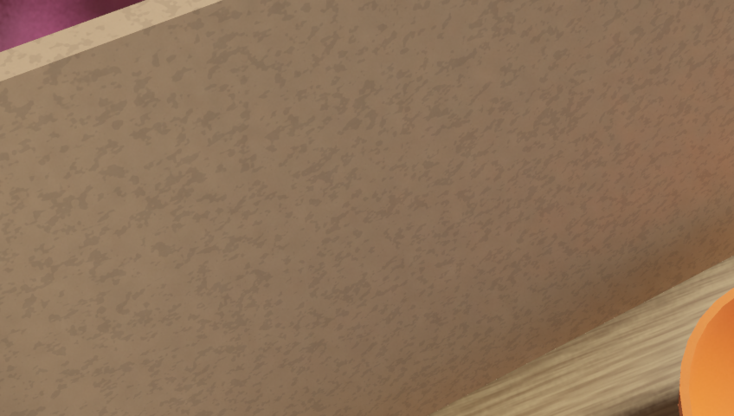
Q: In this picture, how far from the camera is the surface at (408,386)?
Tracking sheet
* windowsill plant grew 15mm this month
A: 395mm
